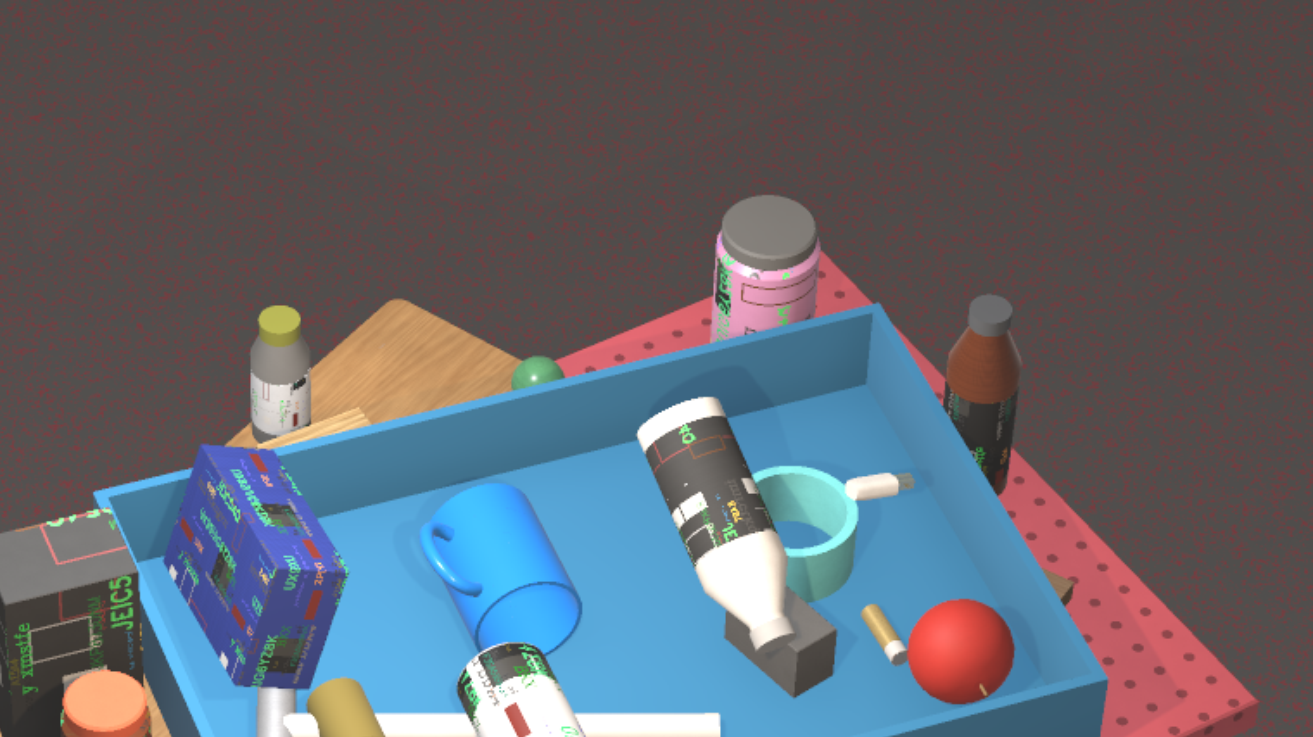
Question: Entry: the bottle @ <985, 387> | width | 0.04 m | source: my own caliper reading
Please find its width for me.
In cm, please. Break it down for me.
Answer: Physical size = 4.0 cm (given)
No estimate is needed, so the answer is 4.0 cm.
